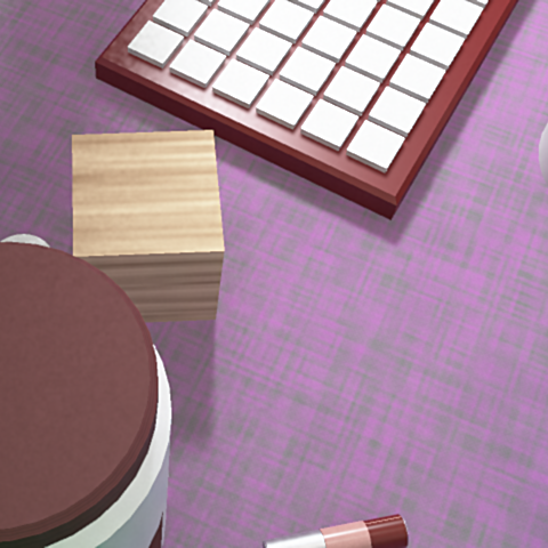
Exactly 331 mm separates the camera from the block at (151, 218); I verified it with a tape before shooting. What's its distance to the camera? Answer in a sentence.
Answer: It's 331 mm away.
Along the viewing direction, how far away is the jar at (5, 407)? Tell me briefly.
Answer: Depth: 228 mm.
